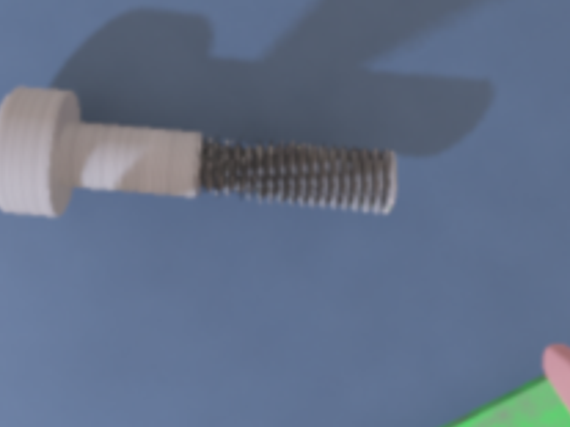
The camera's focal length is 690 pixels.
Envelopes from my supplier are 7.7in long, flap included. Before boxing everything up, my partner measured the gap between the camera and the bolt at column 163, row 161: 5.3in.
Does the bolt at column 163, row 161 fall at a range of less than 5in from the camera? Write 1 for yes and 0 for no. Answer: 0
